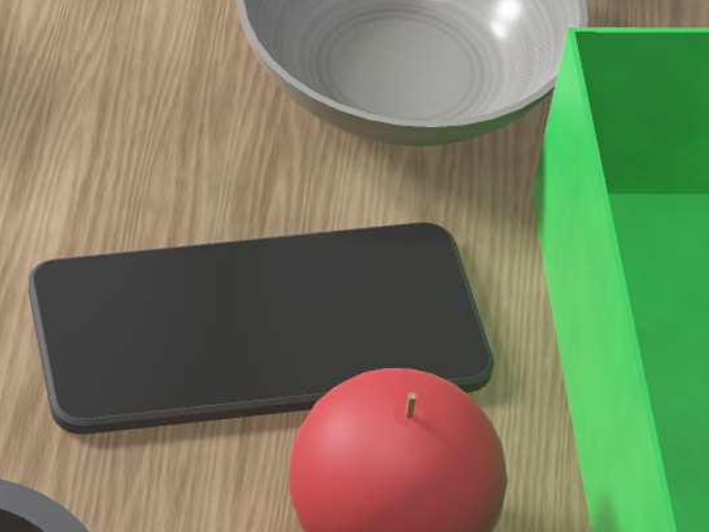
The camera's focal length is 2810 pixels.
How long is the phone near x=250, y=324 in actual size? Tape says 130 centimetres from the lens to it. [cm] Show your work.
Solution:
Distance ≈ 130.0 cm, as given
Opposite edges: (40, 349), (475, 302)
Apparent size = √((475 − 40)² + (349 − 302)²) = 438 px
Physical size = distance × apparent size ÷ focal length = 130.0 × 438 ÷ 2810 = 20.3 cm
